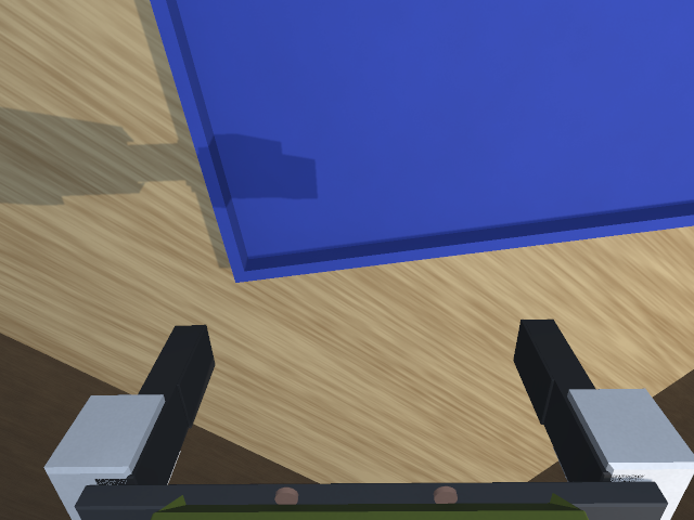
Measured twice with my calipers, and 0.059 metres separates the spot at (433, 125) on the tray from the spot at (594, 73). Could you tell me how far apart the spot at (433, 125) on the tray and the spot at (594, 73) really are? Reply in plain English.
You said it's 0.059 metres.
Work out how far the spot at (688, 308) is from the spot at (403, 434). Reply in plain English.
Straight line: 0.155 metres.
